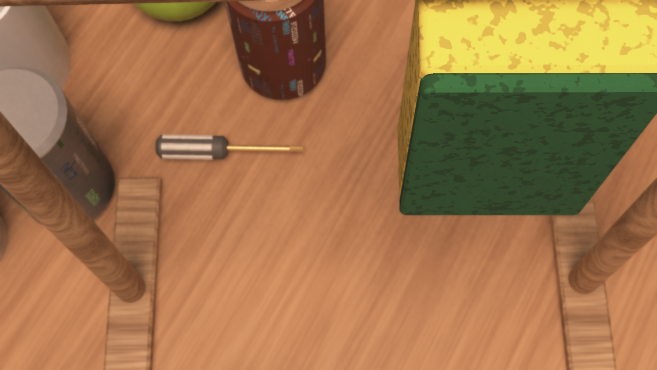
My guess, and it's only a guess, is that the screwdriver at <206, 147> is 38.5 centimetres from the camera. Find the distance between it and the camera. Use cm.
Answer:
61.1
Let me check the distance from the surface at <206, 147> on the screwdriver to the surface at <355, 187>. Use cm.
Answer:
10.8
